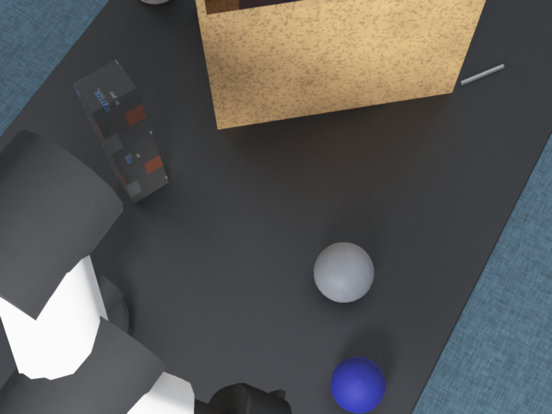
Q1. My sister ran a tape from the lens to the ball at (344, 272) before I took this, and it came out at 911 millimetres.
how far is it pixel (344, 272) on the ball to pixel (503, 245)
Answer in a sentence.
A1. The direct distance between pixel (344, 272) on the ball and pixel (503, 245) works out to 932 millimetres.

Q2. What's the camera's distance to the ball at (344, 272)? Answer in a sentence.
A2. The distance between the lens and the ball at (344, 272) is 911 millimetres.

